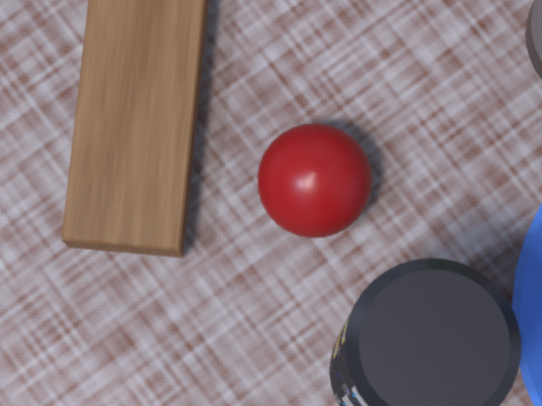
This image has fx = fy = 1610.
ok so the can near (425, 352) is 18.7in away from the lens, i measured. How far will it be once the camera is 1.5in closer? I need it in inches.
17.2
